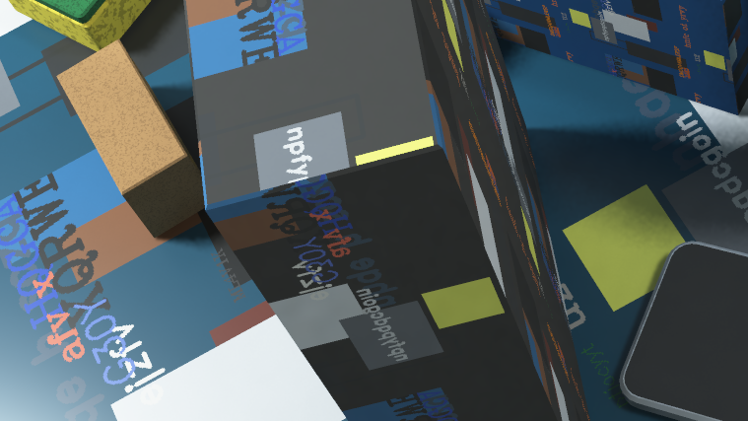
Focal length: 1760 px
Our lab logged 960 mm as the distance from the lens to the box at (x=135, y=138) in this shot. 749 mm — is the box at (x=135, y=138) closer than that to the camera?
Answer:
no
